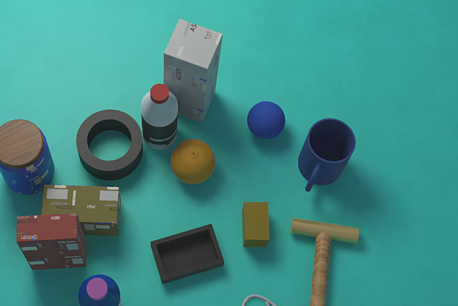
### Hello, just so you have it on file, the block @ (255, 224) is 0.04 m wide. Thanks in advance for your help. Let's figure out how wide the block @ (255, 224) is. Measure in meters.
0.04

